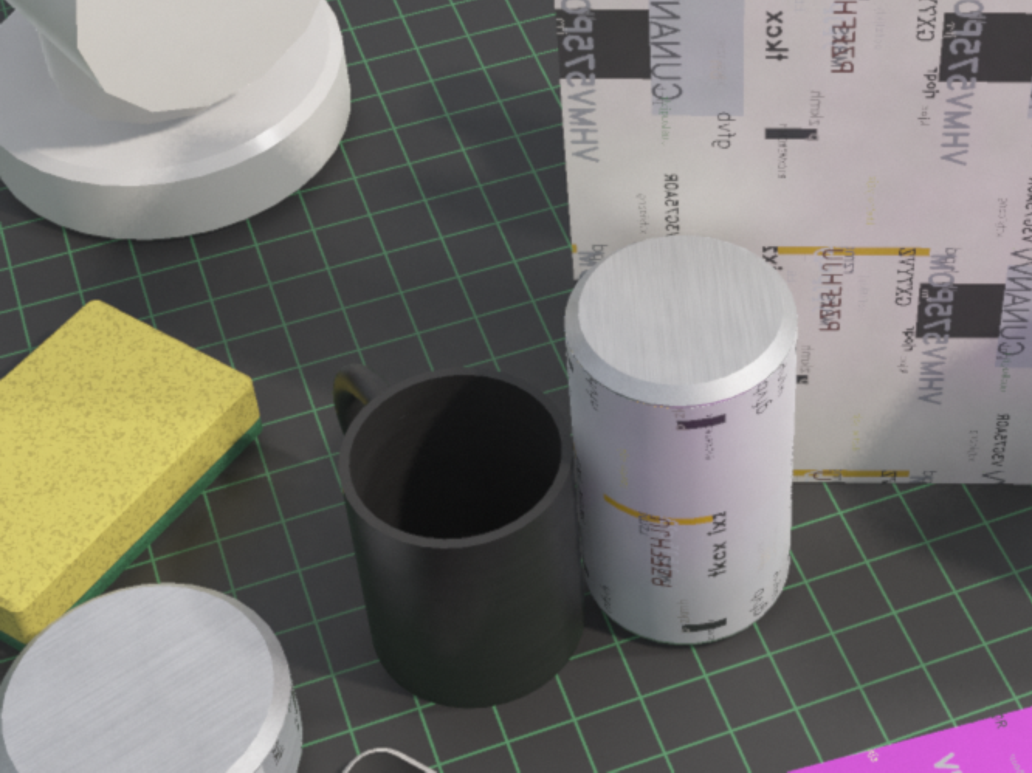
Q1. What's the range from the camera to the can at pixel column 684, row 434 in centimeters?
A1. 62 cm

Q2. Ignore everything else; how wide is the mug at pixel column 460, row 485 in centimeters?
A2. 6.5 cm

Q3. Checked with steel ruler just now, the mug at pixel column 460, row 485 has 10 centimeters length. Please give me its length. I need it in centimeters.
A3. 10 cm

